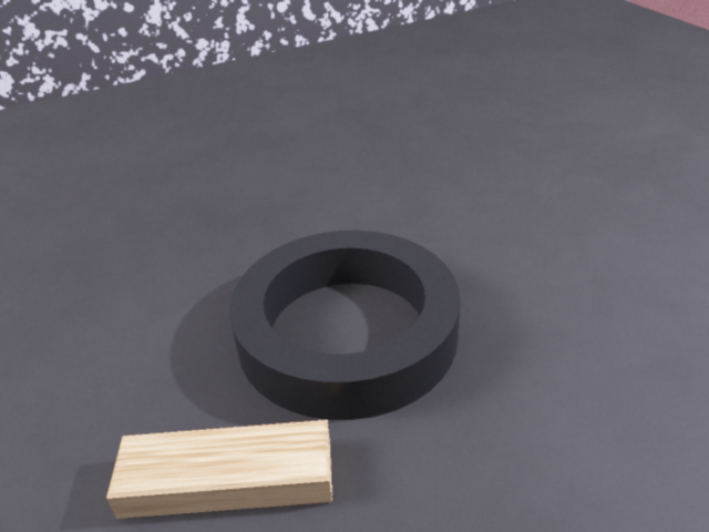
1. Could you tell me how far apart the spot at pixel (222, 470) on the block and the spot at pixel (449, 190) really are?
That's roughly 0.244m.
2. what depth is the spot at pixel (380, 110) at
Close to 0.525m.
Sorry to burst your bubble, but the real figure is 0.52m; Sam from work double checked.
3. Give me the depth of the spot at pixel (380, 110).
Based on your figure, 0.52m.
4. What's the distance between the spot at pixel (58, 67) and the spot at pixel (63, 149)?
It comes to 0.224m.
